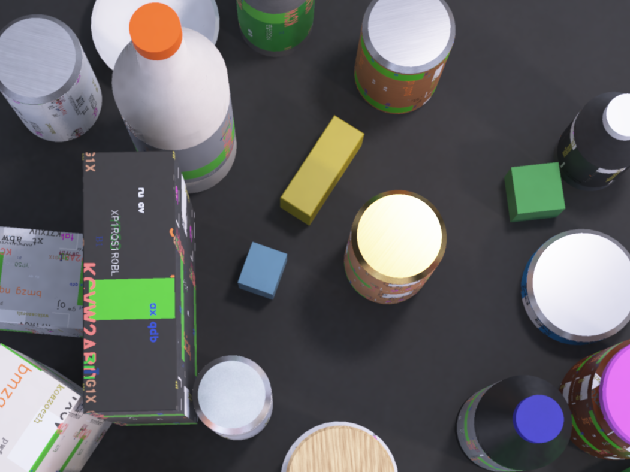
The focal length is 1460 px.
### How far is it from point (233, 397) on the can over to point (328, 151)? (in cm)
22.2 cm

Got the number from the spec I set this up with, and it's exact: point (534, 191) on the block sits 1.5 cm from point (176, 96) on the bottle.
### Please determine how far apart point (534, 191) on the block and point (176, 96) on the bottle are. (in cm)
About 31.8 cm, going by the photo. Is 1.5 cm a typo?

